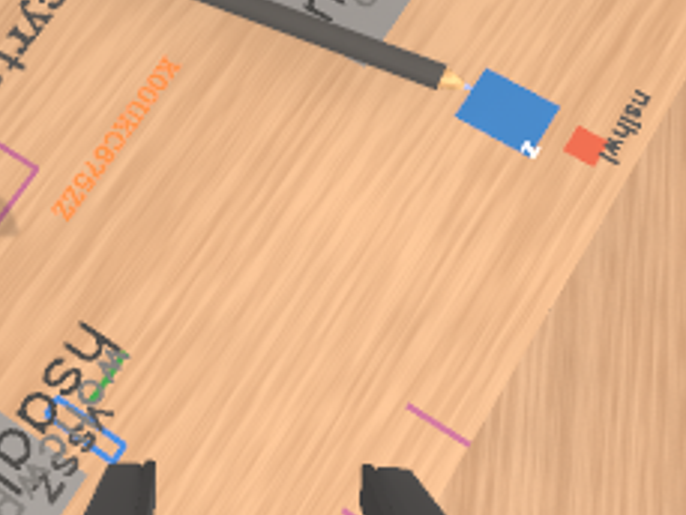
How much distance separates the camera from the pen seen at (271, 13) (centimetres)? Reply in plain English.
Approximately 23.5 cm.
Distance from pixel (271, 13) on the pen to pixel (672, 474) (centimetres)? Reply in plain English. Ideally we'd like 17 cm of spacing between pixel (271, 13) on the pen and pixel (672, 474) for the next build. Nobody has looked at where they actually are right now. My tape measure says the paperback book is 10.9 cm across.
Looks like 16.8 cm.
